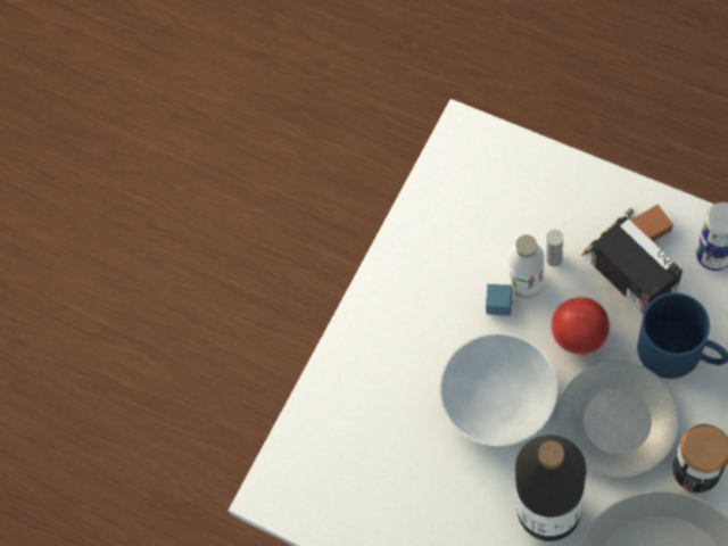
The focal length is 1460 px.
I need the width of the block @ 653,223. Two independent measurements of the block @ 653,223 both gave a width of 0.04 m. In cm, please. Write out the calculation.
Real size ≈ 4.0 cm (your figure)
Answer: 4.0 cm
